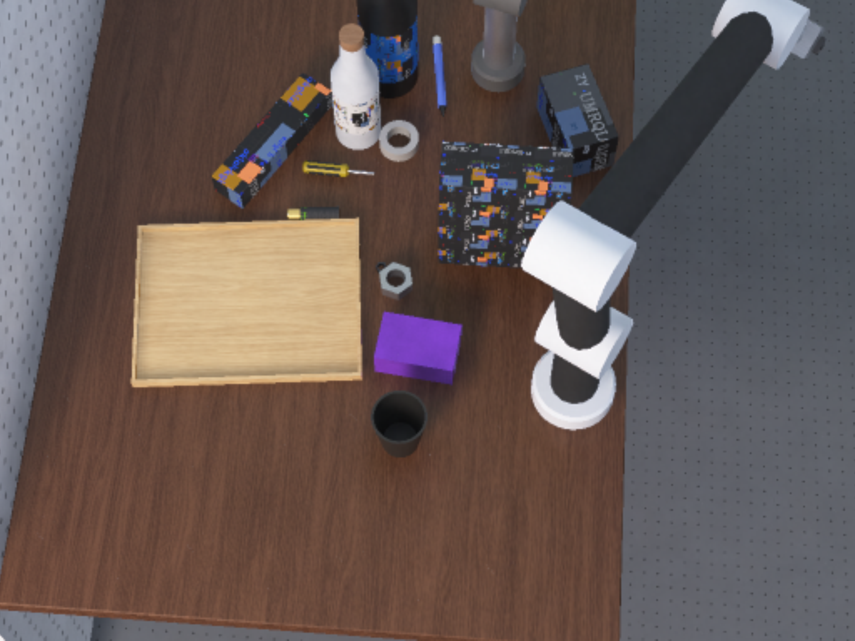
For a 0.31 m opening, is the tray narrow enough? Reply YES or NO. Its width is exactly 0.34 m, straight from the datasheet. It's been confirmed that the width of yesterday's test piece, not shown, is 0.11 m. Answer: NO
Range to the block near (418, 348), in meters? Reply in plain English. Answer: The range from the camera to the block near (418, 348) is 2.6 m.
